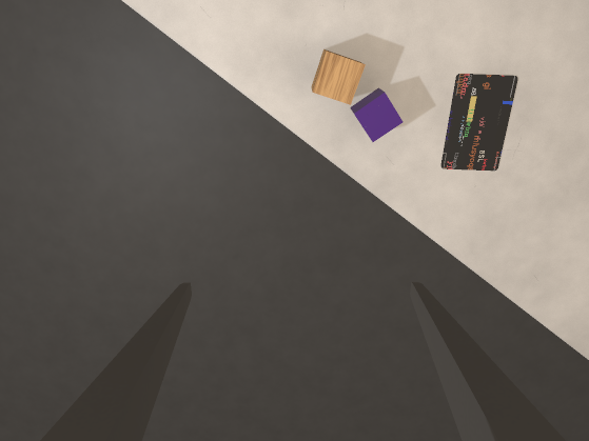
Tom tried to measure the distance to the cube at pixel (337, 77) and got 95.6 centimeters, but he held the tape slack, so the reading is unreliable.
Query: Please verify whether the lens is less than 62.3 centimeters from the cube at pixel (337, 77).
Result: Yes.
